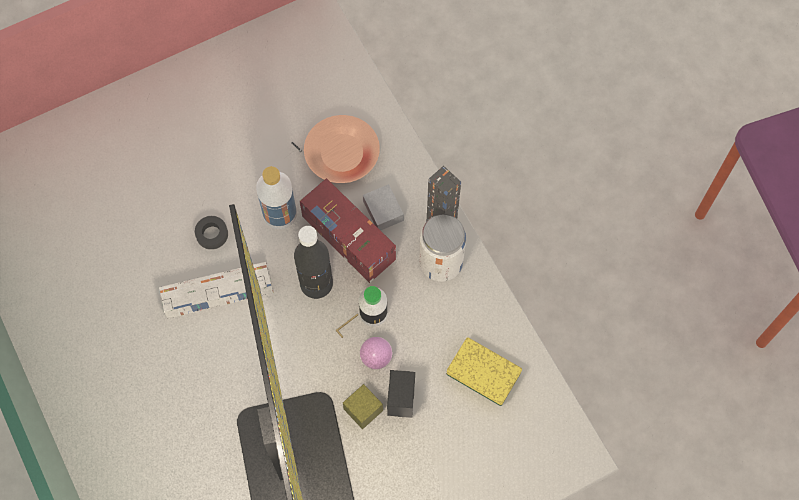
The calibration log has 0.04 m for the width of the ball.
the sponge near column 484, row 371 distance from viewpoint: 1.59 m
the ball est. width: 0.04 m
